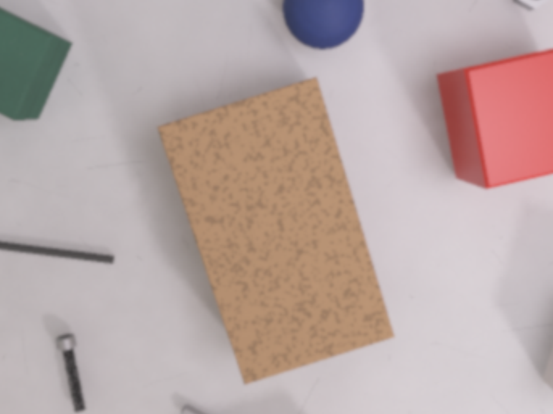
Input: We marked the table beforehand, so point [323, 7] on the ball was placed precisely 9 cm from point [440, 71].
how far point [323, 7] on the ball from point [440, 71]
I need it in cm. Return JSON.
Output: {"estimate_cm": 9}
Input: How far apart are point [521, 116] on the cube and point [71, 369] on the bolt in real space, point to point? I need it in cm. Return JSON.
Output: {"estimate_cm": 28.8}
